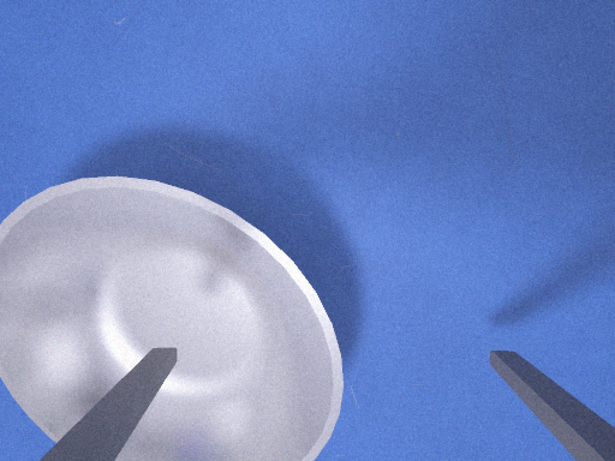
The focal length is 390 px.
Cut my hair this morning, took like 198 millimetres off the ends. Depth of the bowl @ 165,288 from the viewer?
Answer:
149 millimetres
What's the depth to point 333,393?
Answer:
119 millimetres
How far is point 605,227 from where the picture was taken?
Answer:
120 millimetres
